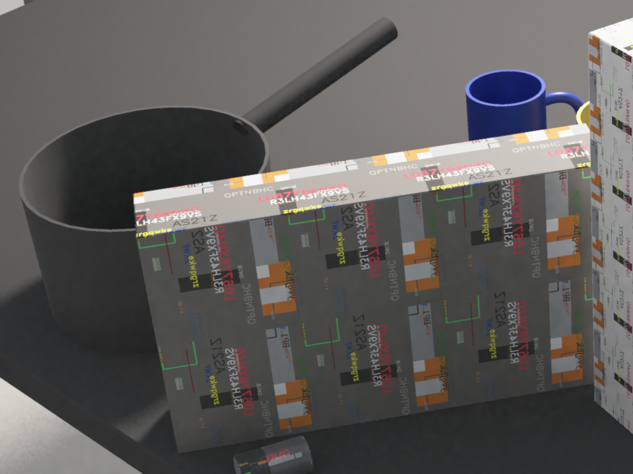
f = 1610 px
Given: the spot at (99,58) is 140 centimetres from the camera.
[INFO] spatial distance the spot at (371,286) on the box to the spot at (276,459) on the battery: 10.9 centimetres.
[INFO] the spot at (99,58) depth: 140 centimetres.
